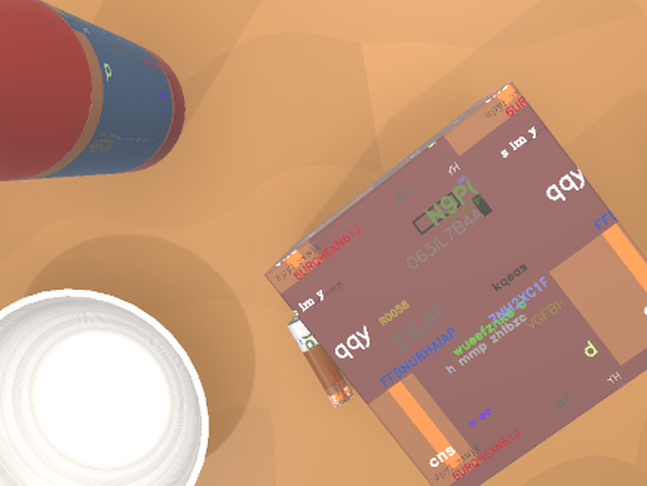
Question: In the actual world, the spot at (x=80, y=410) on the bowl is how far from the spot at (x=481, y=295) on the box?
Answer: 20.7cm

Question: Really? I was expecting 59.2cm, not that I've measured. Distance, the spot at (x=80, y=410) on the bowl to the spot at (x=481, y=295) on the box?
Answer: 20.7cm

